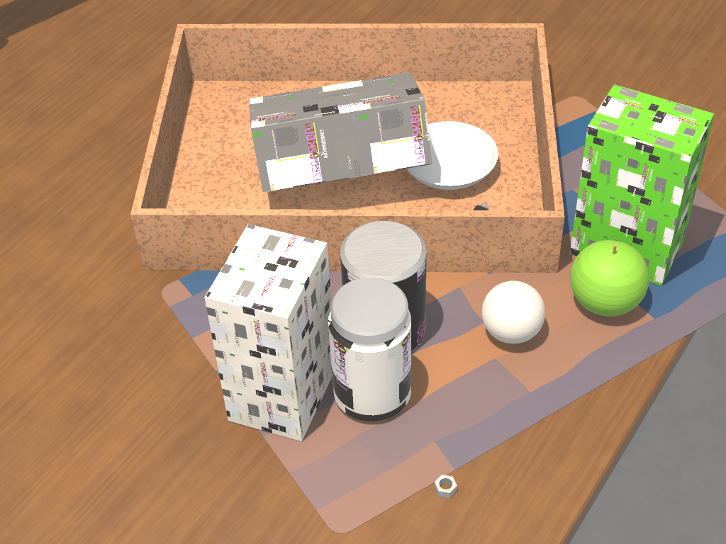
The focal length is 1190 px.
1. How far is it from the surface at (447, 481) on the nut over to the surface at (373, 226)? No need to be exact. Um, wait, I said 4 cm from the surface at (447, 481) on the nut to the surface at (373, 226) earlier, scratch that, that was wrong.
approx. 23 cm
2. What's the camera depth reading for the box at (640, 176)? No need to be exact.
approx. 104 cm
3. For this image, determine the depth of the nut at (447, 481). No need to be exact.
approx. 98 cm
